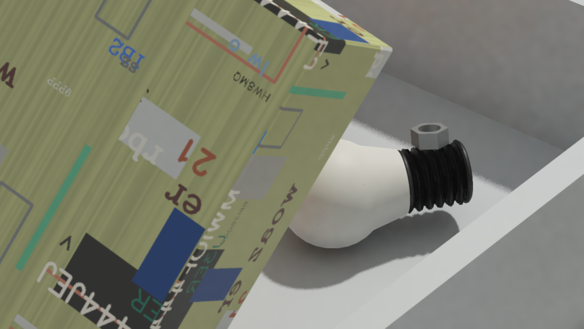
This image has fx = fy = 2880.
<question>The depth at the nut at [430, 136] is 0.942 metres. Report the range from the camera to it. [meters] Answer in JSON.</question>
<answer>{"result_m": 0.942}</answer>
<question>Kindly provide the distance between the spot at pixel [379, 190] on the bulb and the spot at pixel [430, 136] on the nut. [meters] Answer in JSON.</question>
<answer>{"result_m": 0.026}</answer>
